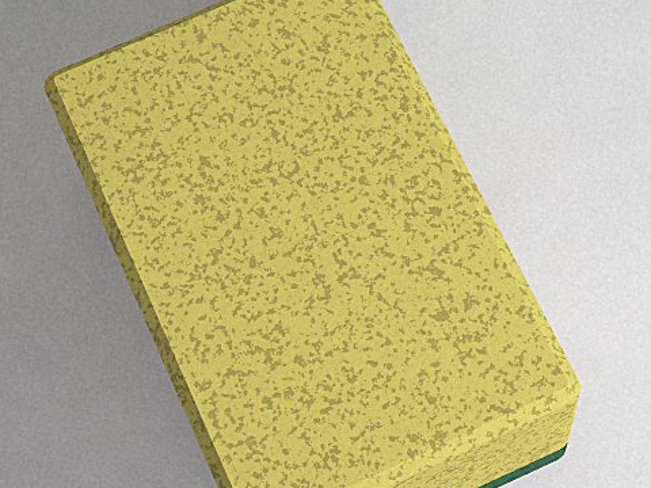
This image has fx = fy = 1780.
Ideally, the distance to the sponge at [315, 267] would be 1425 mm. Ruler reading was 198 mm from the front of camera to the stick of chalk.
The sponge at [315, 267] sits 272 mm from the camera.
